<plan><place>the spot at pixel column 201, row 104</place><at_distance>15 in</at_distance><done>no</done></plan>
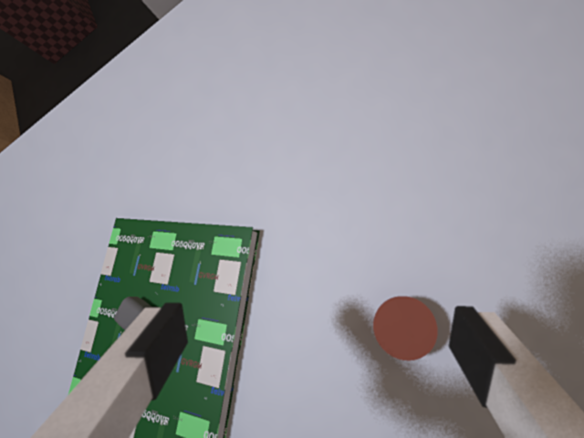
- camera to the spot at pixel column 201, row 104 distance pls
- I'd estimate 11 in.
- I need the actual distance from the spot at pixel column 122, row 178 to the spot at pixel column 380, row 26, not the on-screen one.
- ~10 in
